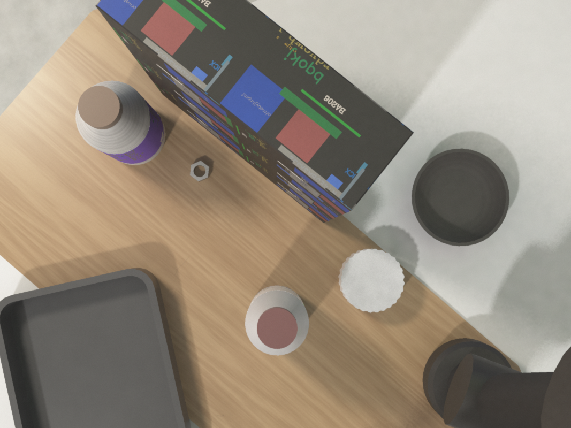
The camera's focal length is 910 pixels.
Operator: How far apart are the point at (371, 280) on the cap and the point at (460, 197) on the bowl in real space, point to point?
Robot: roughly 11.4 centimetres
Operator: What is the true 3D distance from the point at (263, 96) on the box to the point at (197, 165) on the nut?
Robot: roughly 30.6 centimetres
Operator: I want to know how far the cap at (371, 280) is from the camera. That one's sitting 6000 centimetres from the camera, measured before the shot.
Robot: Roughly 78.4 centimetres. The 6000 centimetres figure must have the wrong number or unit.
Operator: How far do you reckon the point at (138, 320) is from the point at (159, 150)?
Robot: roughly 15.3 centimetres
